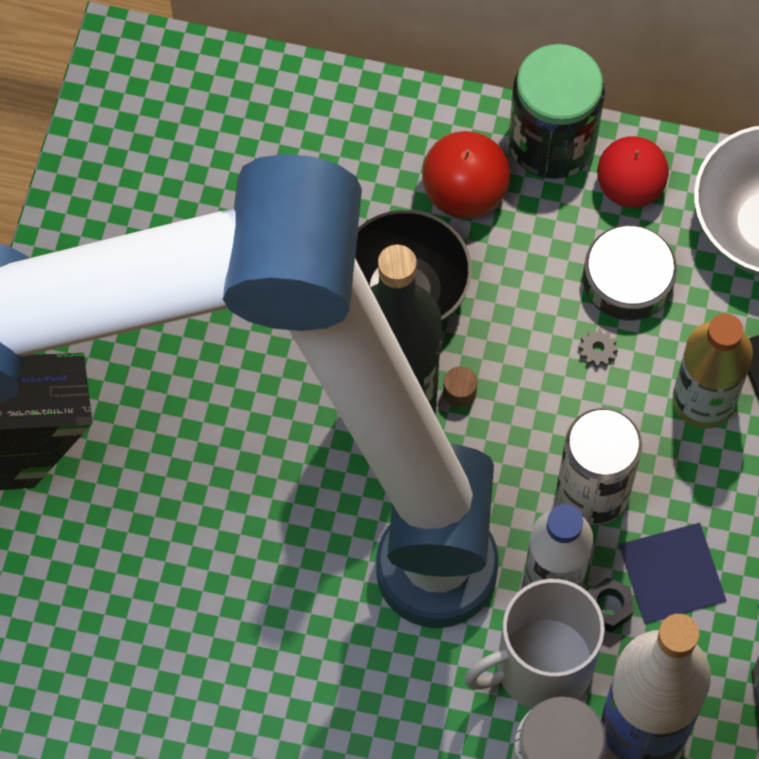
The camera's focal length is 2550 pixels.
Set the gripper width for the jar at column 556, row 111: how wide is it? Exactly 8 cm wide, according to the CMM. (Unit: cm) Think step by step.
Physical size = 8.0 cm (as stated)
So the width is 8.0 cm.
